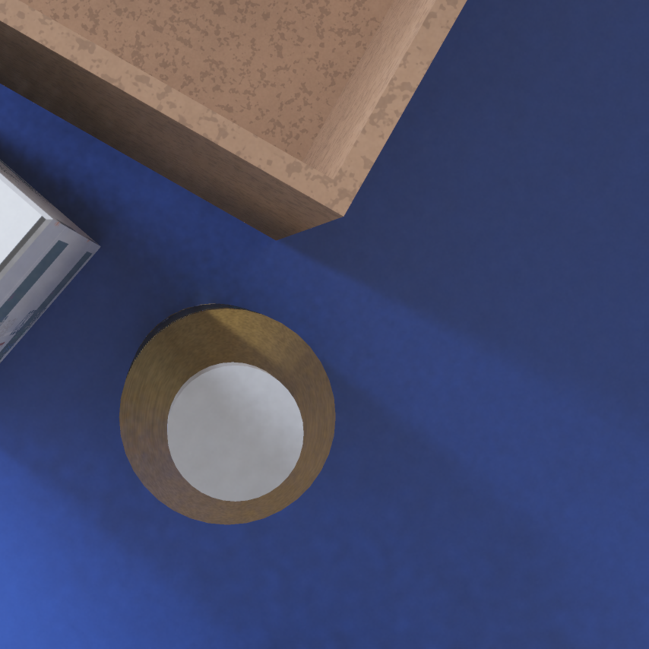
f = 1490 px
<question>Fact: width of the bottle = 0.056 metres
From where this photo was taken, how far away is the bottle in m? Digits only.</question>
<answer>0.349</answer>
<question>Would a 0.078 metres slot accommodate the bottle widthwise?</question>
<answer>Yes</answer>
